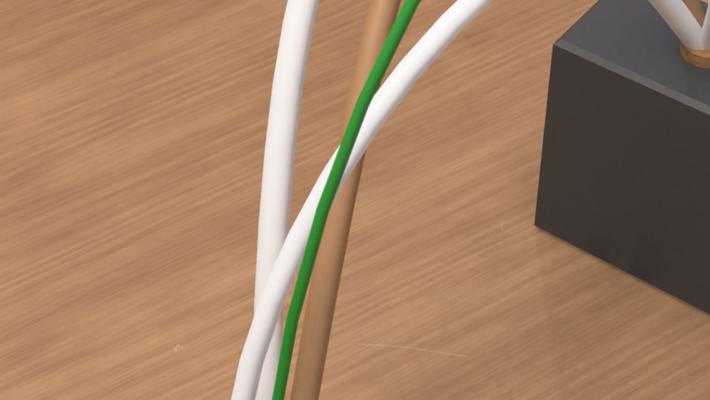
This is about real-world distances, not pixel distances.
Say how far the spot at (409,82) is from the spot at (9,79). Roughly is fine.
35 cm
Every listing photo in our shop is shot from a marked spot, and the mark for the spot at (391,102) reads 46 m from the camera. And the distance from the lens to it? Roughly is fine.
That 46 m doesn't fit this picture. I'd estimate 46 cm.
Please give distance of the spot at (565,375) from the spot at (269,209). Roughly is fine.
20 cm
